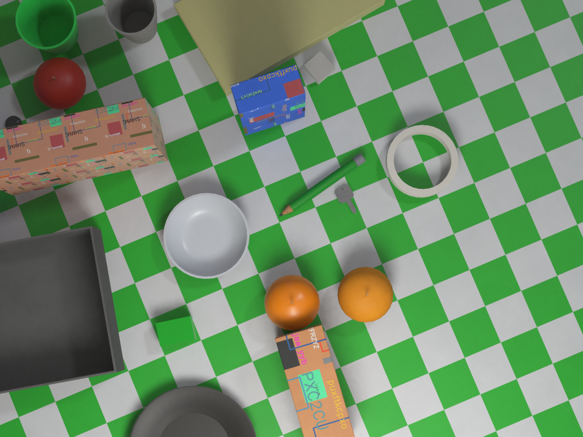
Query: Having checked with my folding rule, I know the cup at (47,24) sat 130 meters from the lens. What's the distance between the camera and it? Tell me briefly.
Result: About 1.69 meters, going by the photo. Is 130 meters a typo?
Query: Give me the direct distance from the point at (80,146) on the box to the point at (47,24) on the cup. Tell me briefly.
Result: About 0.25 meters.
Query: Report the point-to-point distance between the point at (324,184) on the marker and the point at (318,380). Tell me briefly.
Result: Somewhere around 0.27 meters.
